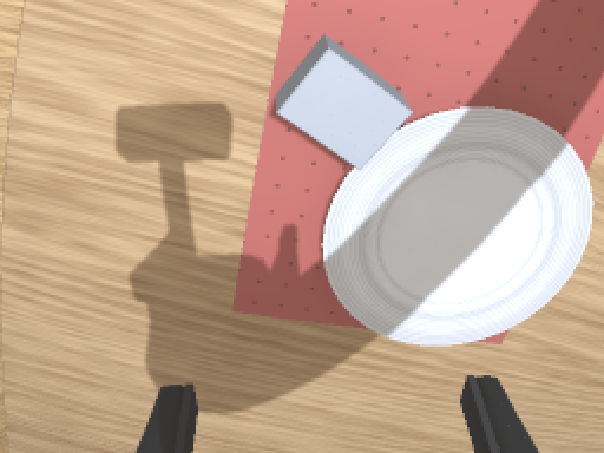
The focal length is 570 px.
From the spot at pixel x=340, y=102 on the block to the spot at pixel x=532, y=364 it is 405 mm.
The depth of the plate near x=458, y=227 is 496 mm.
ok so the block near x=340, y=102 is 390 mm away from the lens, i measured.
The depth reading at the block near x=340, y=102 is 390 mm.
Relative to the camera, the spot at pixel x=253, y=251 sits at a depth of 510 mm.
